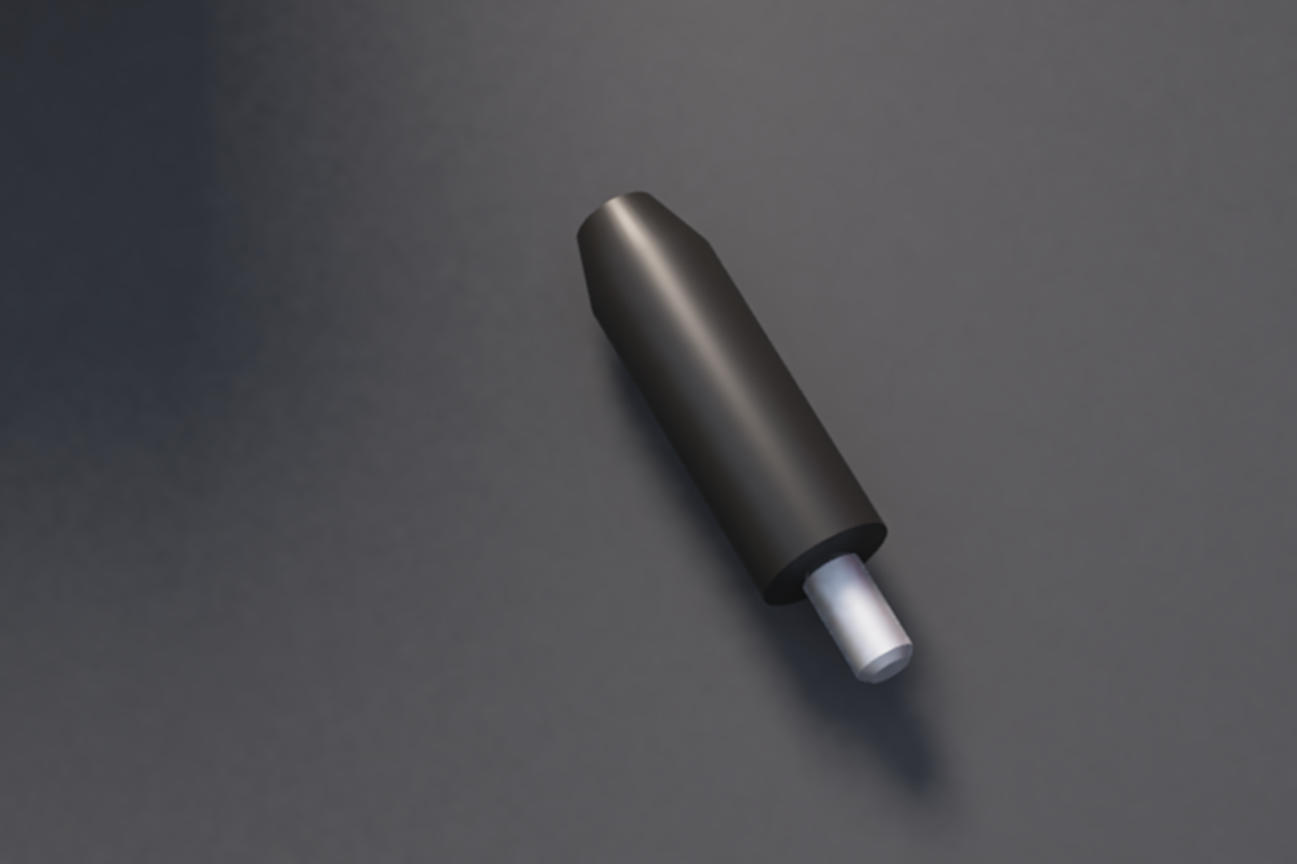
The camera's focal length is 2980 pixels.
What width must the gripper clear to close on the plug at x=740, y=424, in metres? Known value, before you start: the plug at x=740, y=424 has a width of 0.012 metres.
0.012 metres

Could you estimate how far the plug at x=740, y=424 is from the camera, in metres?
~0.254 metres

